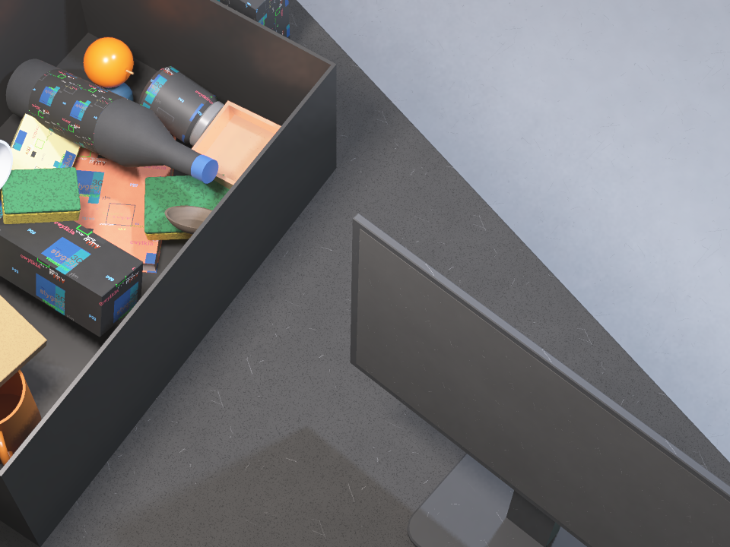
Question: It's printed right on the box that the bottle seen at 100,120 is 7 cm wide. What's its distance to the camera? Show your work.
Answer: Actual size ≈ 7.0 cm (given)
Endpoints: (100, 154), (126, 98)
Apparent size = √((126 - 100)² + (154 - 98)²) = 62 px
Focal length ≈ 1480 px
Depth = focal length · actual size / apparent size = 1480 · 7.0 / 62 = 167.1 cm
